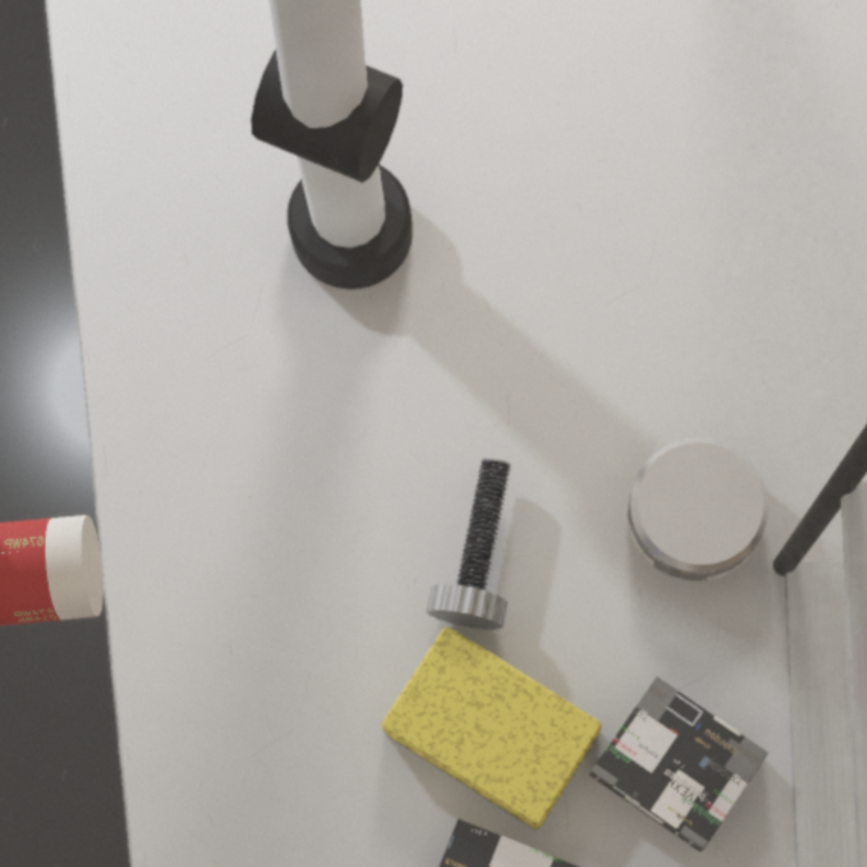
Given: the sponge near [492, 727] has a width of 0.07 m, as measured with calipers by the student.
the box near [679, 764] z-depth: 1.05 m
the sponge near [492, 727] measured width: 0.07 m
